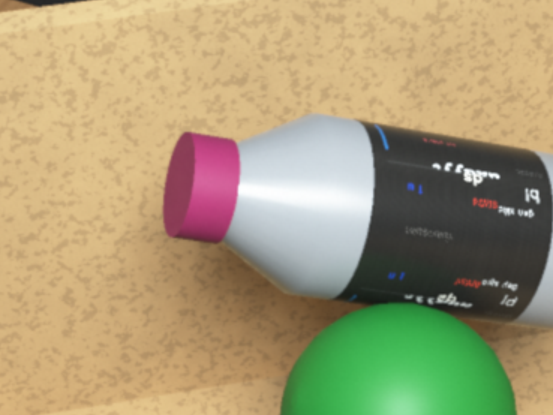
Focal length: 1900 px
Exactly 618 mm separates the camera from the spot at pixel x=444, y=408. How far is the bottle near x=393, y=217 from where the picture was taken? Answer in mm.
642 mm.
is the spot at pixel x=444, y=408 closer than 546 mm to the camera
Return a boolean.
False
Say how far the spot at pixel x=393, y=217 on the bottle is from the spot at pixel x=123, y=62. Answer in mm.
145 mm.
